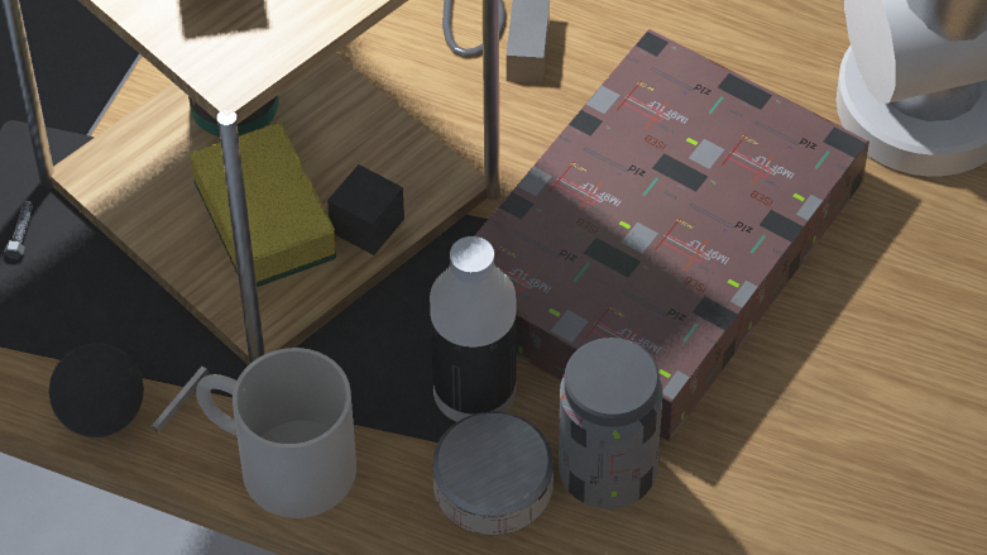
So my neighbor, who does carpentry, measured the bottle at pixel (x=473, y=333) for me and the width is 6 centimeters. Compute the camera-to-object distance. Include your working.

True size ≈ 6.0 cm, as given
Endpoints: (431, 329), (514, 329)
Size in the image = 514 − 431 = 83 px
Focal length ≈ 2880 px
Depth = focal length × true size / size in the image = 2880 × 6.0 / 83 = 208.2 cm
